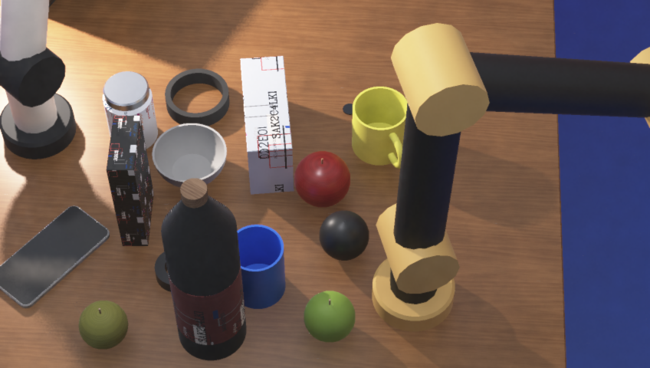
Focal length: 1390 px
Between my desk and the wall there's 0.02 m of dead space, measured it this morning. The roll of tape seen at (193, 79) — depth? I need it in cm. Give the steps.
Physical size ≈ 9.1 cm
Opposite edges: (165, 97), (228, 97)
Size in the image = 228 - 165 = 63 px
Depth = focal length · physical size / size in the image = 1390 · 9.1 / 63 = 200.8 cm
